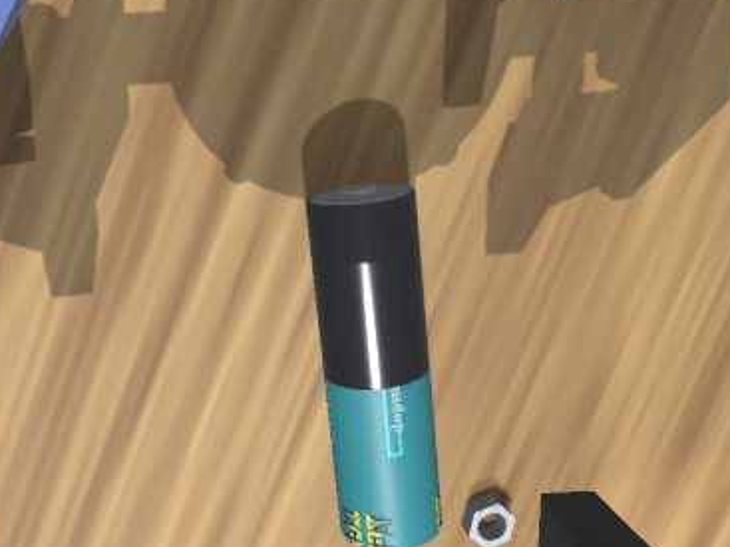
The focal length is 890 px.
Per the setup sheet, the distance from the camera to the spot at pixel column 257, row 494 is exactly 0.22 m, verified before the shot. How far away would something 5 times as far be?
1.1 m

